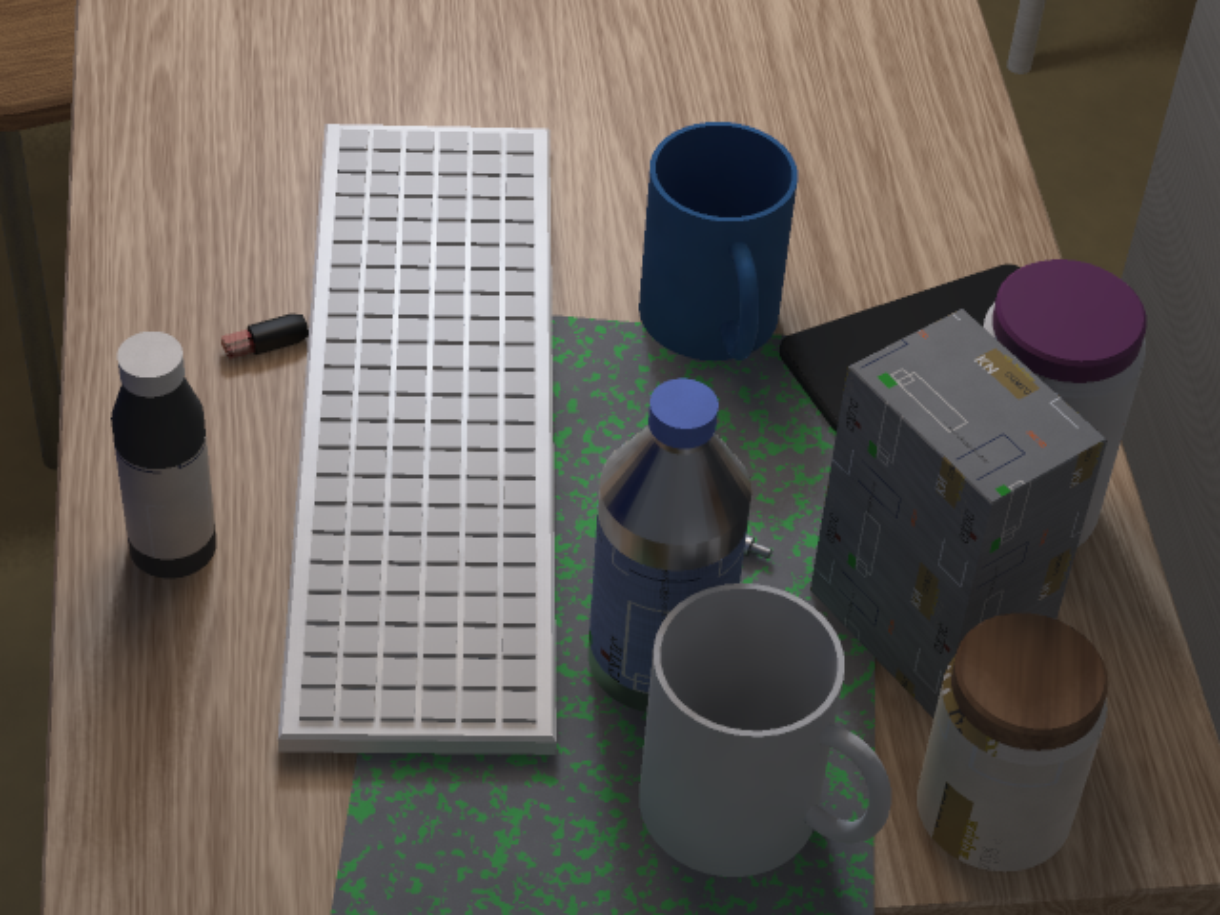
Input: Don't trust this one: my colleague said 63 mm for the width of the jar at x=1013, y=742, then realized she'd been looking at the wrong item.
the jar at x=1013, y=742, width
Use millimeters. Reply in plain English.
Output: Edge to edge, the jar at x=1013, y=742 spans 71 mm.
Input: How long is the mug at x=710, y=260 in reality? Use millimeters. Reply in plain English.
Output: The true length of the mug at x=710, y=260, not its pixel size, is 127 mm.
